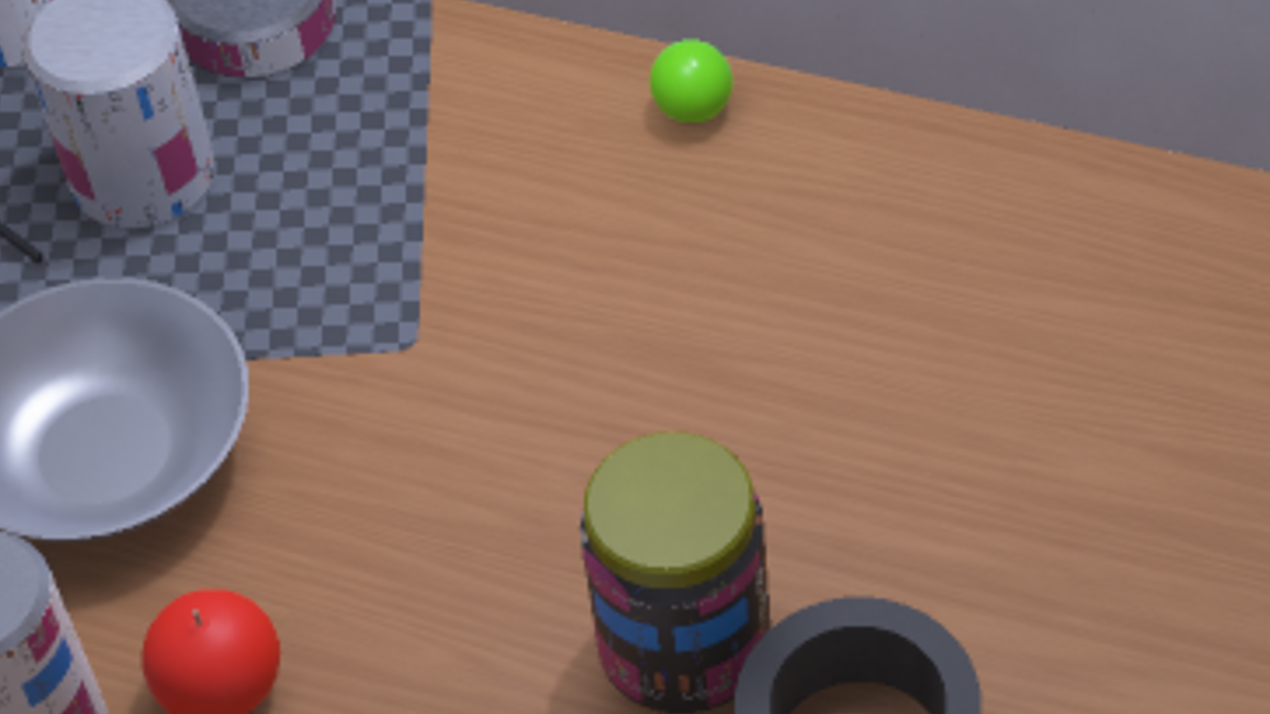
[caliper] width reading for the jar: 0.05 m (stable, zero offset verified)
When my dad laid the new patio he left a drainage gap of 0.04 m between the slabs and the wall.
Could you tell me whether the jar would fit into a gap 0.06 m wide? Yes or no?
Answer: Yes
